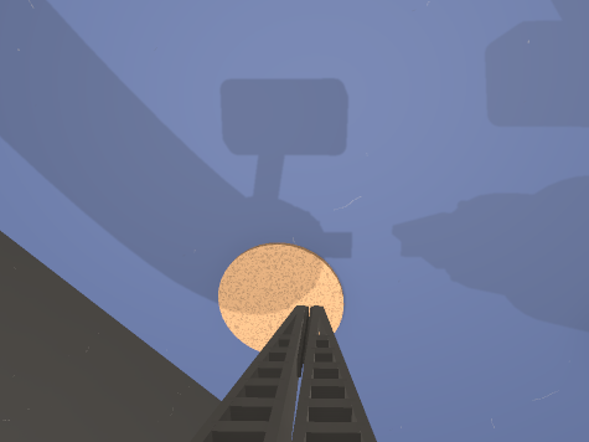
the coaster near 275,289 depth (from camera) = 24.8 cm
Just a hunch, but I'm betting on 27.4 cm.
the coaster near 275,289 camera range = 24.8 cm
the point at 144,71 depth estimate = 21.8 cm
